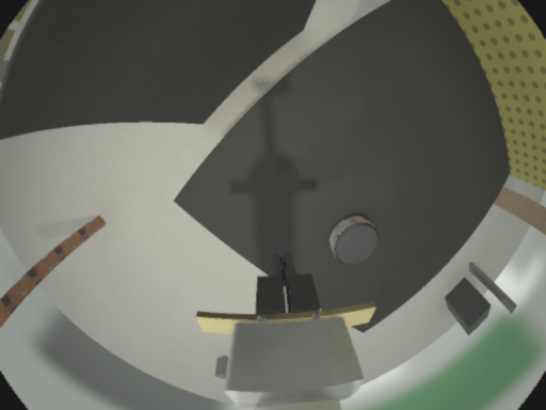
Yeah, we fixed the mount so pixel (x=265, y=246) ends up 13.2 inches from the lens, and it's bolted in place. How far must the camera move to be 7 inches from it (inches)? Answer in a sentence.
That comes to 6.2 inches.
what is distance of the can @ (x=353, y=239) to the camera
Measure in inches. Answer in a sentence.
That's 11.8 inches.
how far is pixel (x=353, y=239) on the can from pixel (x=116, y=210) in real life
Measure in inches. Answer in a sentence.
I get 57.8 inches.
